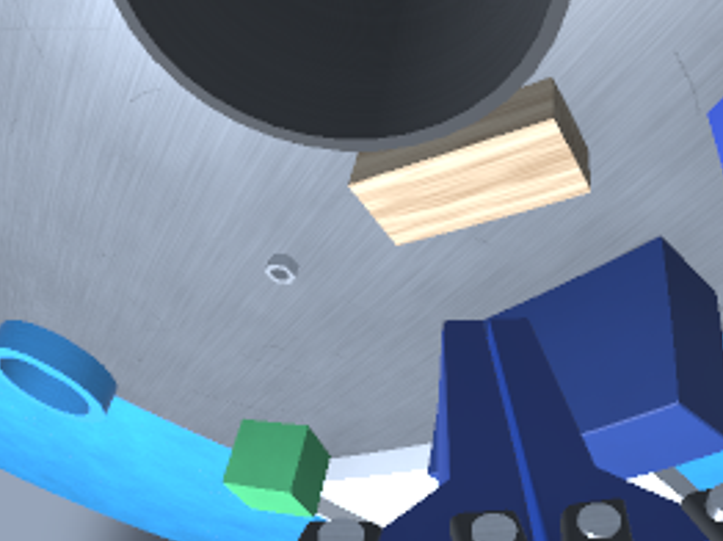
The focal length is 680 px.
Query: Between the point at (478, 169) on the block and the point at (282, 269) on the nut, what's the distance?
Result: Roughly 12cm.
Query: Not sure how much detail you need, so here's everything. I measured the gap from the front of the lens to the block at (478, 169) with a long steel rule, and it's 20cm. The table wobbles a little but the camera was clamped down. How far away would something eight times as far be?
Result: It works out to 160cm.
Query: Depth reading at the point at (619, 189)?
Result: 22cm.
